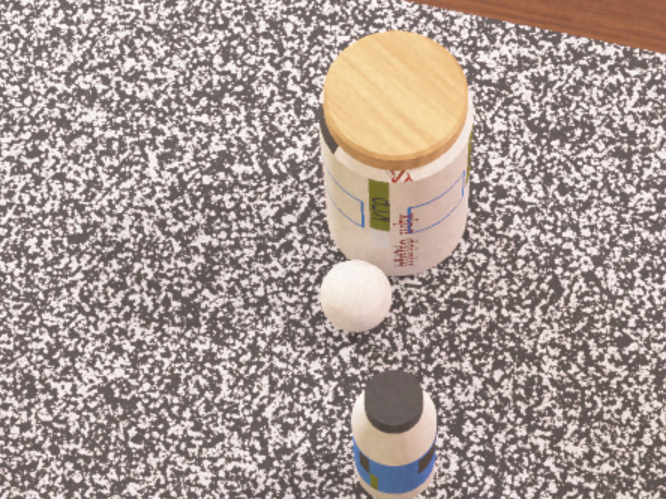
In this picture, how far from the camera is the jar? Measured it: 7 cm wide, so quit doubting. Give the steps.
Actual span ≈ 7.0 cm, as given
Edge pixels: (321, 153), (470, 153)
Span in pixels = 470 - 321 = 149 px
Focal length ≈ 2000 px
Depth = focal length · actual span / span in pixels = 2000 · 7.0 / 149 = 94.0 cm
